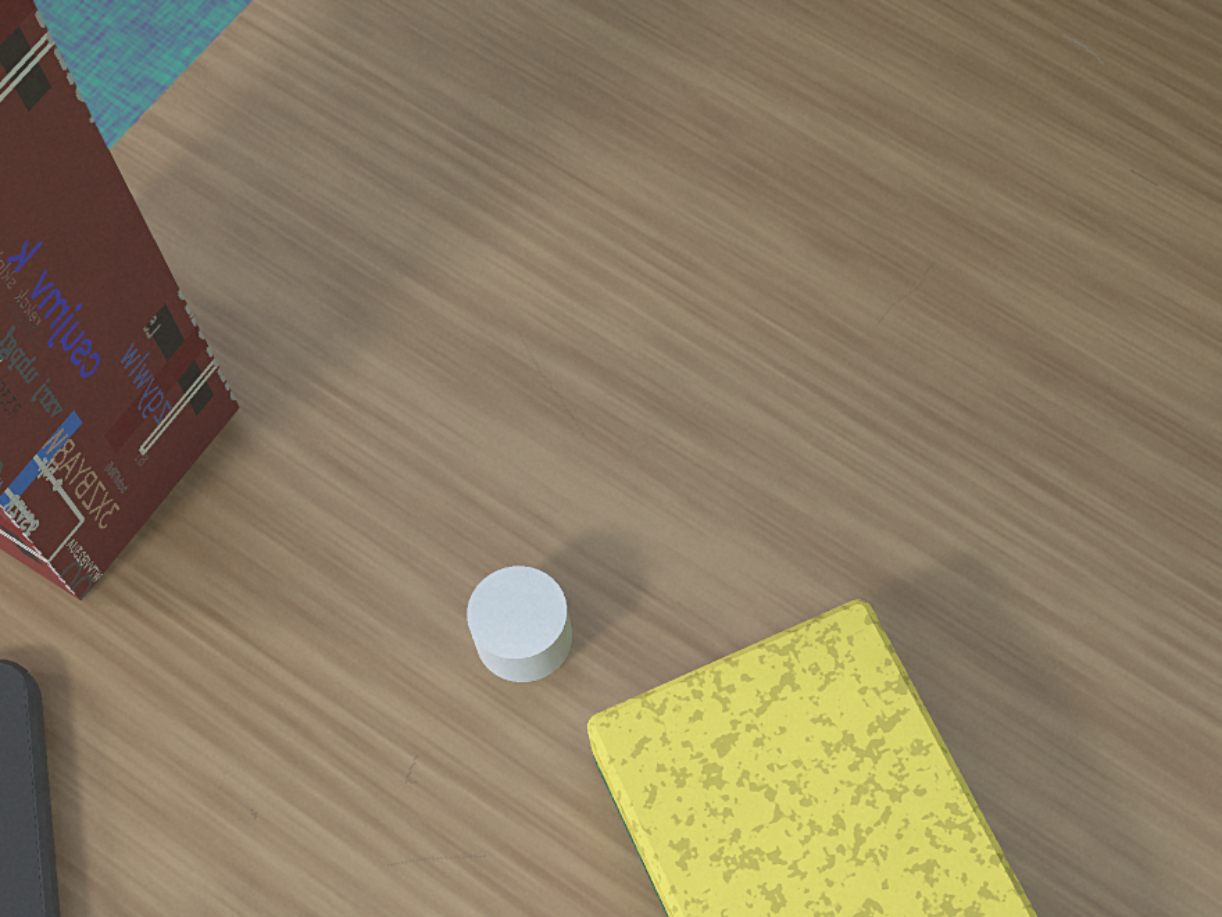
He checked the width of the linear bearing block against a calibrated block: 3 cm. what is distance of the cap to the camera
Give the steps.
True size: about 2.4 cm
Edges: (473, 640), (566, 607)
Apparent size = sqrt((566 - 473)^2 + (640 - 607)^2) = 99 px
Focal length: about 1980 px
Depth = focal length * true size / apparent size = 1980 * 2.4 / 99 = 48.0 cm
